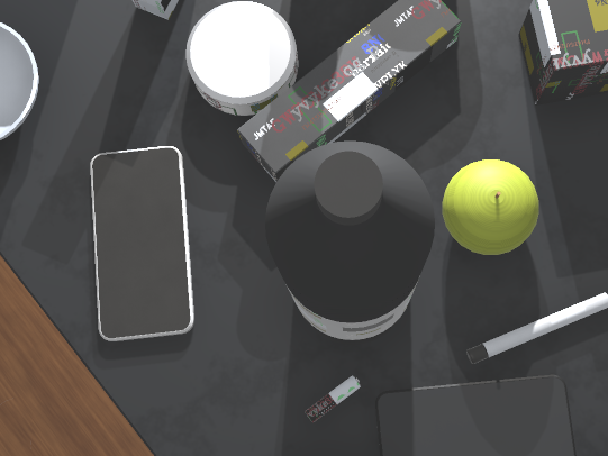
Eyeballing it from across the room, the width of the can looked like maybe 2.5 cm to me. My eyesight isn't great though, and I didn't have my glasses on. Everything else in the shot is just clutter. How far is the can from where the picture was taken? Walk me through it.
Actual size ≈ 8.6 cm
Opposite edges: (197, 90), (284, 21)
Size in pixels = sqrt((284 - 197)^2 + (90 - 21)^2) = 111 px
Focal length ≈ 930 px
Depth = focal length * actual size / size in pixels = 930 * 8.6 / 111 = 72.1 cm
